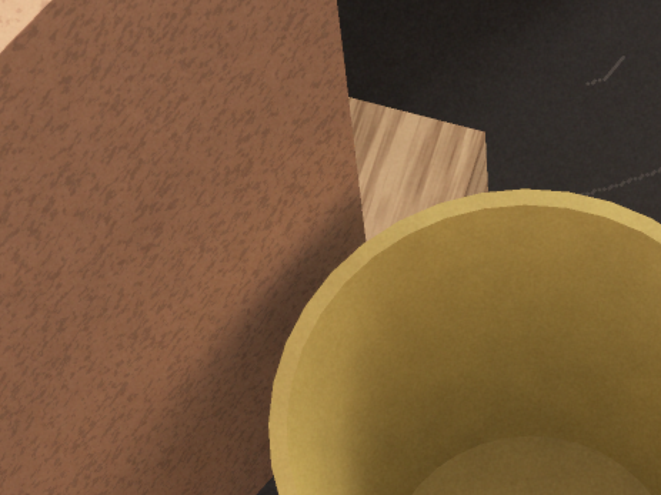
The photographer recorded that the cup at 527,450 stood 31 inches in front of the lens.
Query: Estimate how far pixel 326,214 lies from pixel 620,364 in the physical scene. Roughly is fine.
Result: about 3 inches
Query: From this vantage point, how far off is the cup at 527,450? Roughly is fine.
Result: 31 inches
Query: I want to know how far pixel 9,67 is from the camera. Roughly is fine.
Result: about 22 inches
